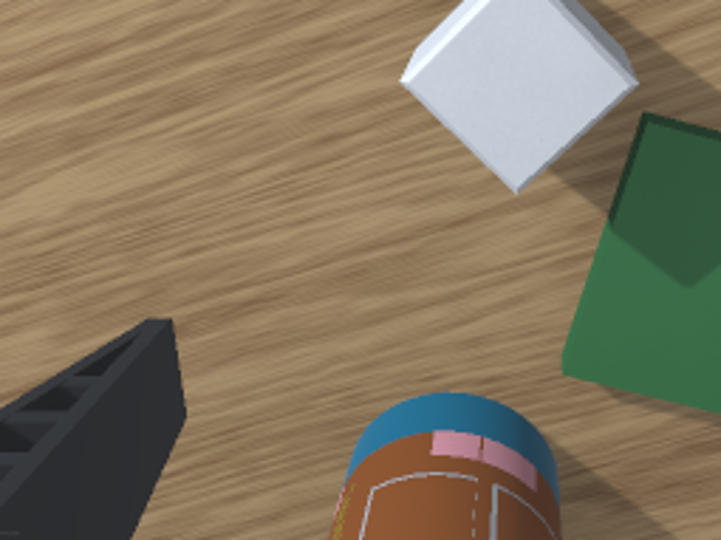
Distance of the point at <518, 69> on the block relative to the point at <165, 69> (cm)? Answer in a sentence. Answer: The point at <518, 69> on the block and the point at <165, 69> are 7.4 cm apart.
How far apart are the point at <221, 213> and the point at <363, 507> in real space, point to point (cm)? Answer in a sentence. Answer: The point at <221, 213> and the point at <363, 507> are 6.6 cm apart.
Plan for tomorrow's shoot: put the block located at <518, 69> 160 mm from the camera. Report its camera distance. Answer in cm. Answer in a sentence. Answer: The block located at <518, 69> has a depth from the camera of 15.4 cm.
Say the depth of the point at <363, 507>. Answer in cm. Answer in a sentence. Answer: The point at <363, 507> has a depth from the camera of 18.9 cm.
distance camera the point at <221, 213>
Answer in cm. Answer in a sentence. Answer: The point at <221, 213> sits 20.4 cm from the camera.
